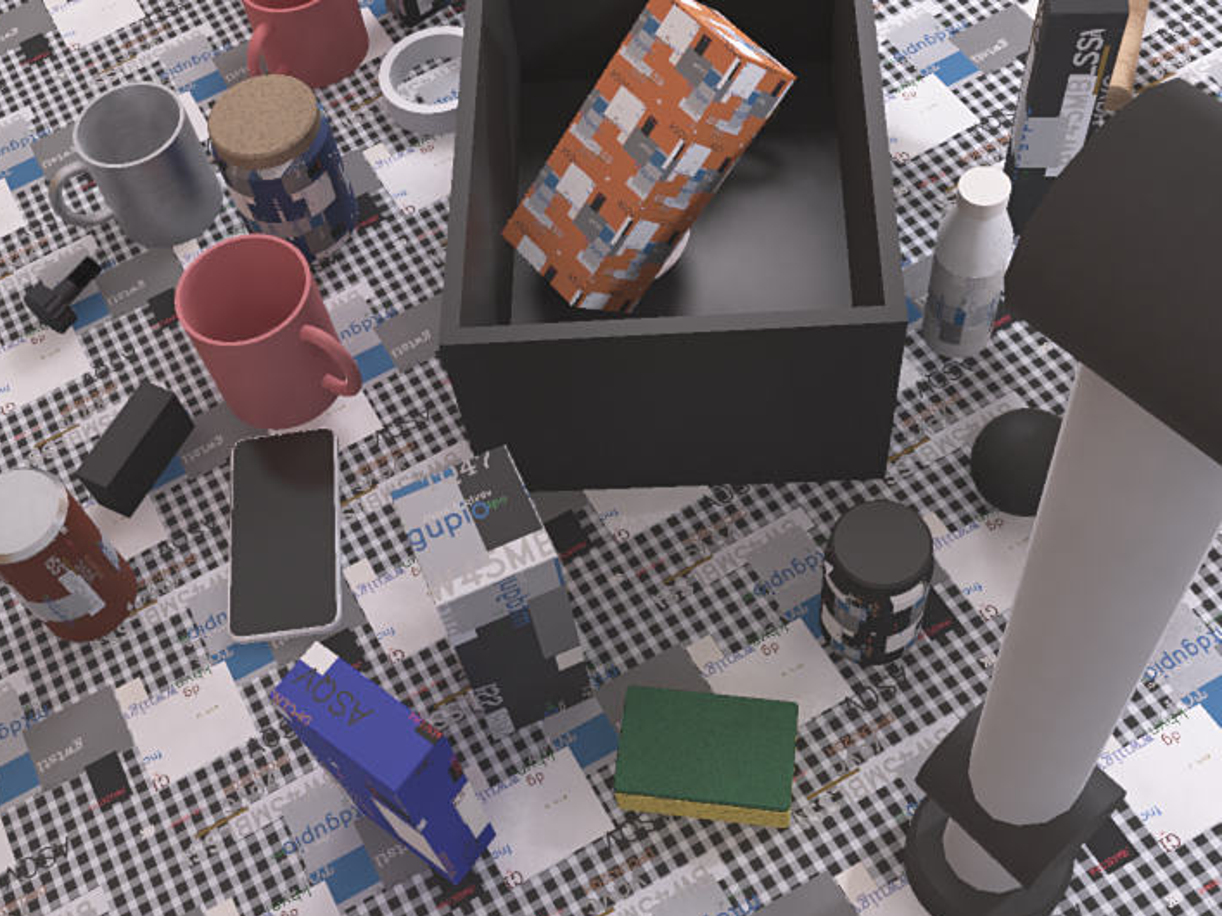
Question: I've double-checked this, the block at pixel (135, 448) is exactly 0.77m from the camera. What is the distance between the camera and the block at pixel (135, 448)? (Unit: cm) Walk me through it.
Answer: Distance ≈ 77.0 cm (your figure)
Answer: 77.0 cm
